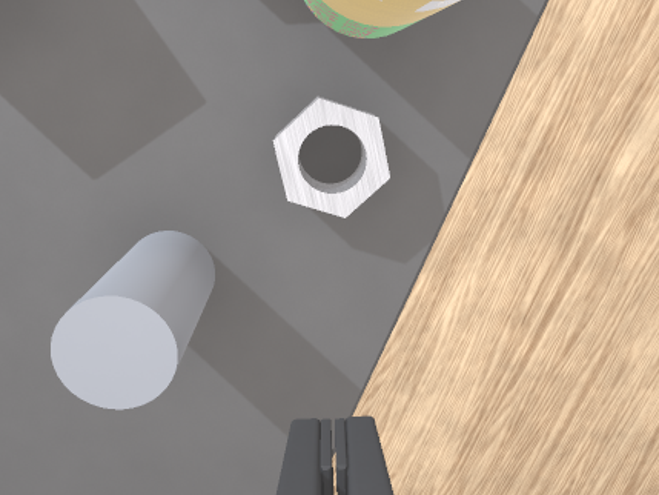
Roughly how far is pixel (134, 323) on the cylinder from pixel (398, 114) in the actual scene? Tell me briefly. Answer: Straight-line distance, pixel (134, 323) on the cylinder to pixel (398, 114): 12.4 centimeters.
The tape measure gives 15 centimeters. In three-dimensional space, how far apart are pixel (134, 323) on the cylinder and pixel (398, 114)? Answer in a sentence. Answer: As the crow flies, pixel (134, 323) on the cylinder to pixel (398, 114) is 15 centimeters.
